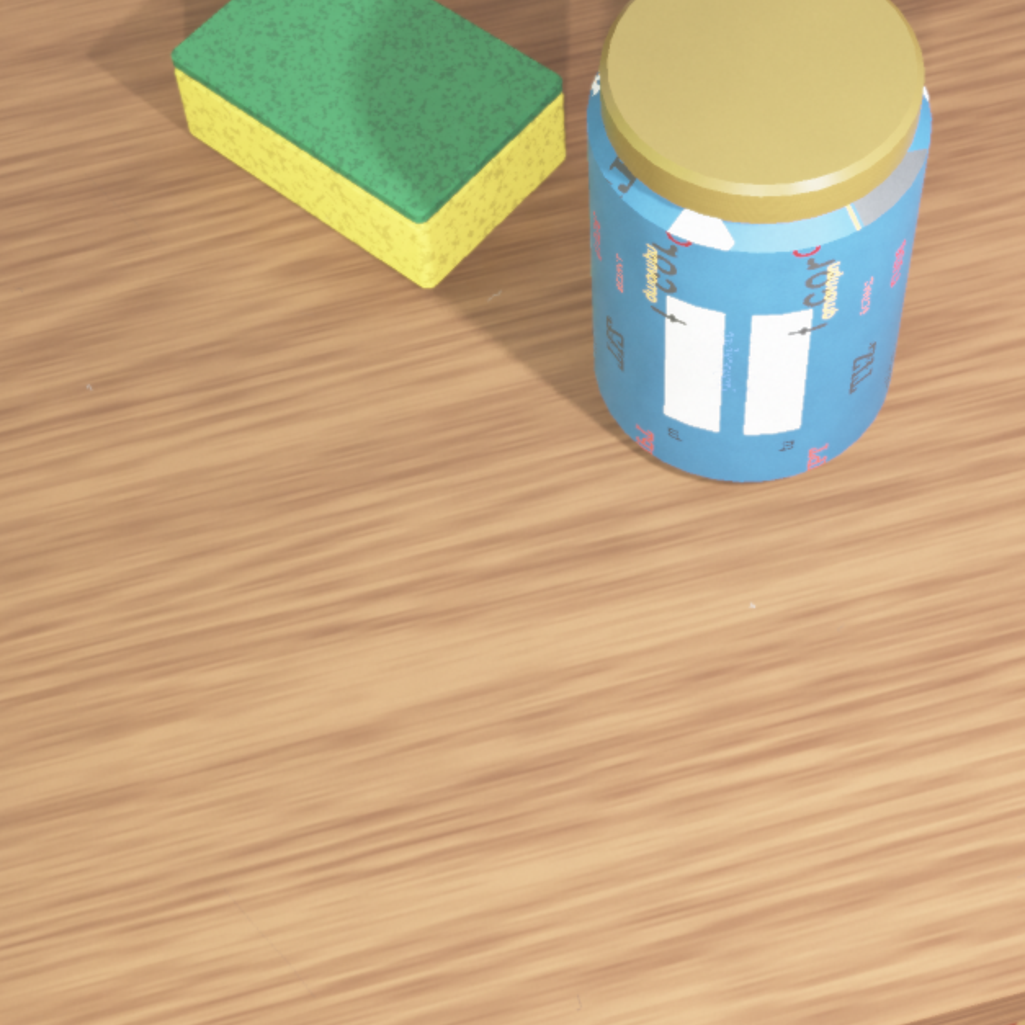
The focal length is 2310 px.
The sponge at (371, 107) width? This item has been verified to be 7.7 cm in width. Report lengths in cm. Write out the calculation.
Physical size ≈ 7.7 cm, as given
There's nothing to calculate: the width is 7.7 cm.
